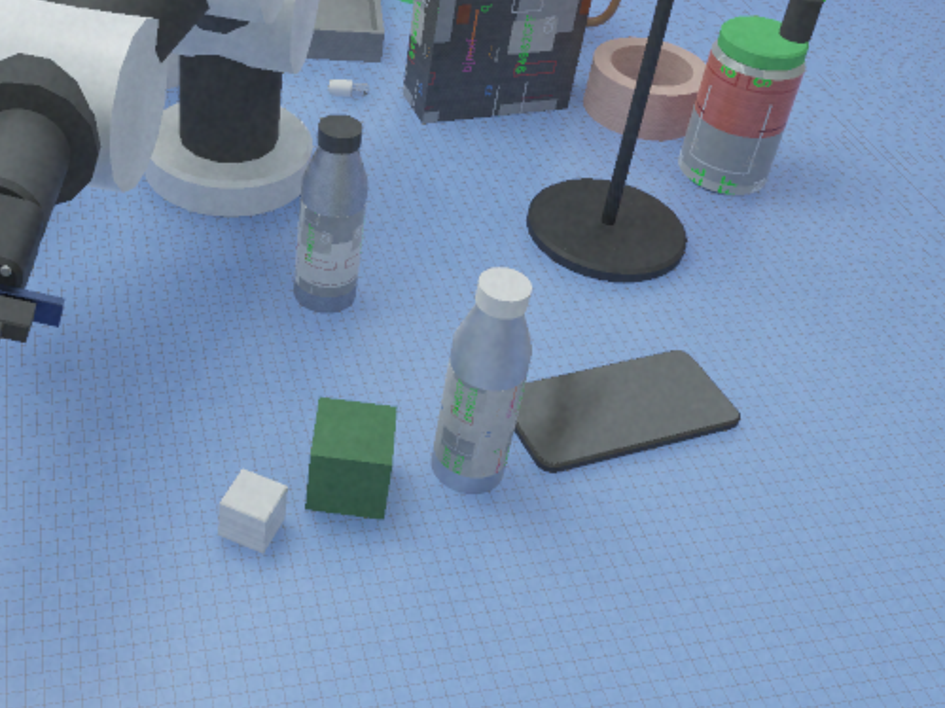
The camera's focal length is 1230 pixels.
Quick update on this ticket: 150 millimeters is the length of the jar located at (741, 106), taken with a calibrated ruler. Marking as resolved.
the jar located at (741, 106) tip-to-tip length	150 millimeters
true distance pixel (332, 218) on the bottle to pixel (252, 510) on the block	221 millimeters
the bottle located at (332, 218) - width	44 millimeters
